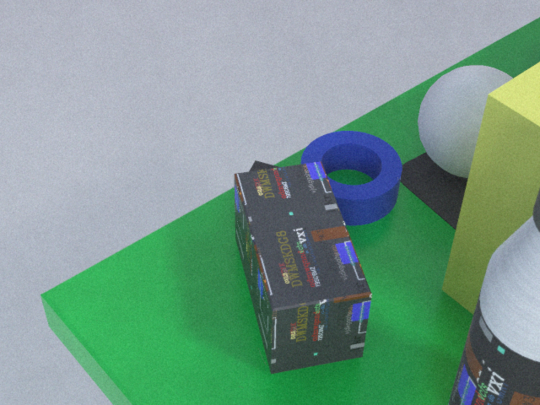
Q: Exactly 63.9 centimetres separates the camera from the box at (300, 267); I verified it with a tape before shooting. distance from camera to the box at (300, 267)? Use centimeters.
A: 63.9 centimetres.
